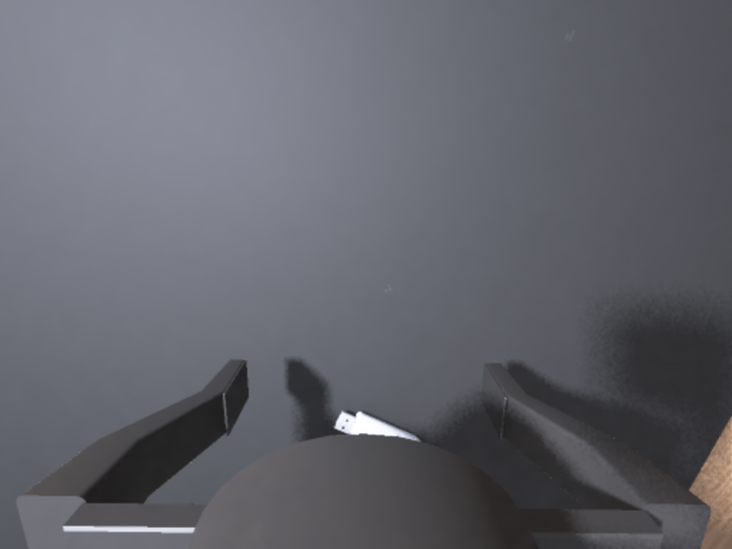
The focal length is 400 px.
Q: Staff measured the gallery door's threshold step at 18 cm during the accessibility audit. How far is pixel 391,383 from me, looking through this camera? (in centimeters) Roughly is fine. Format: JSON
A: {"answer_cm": 17}
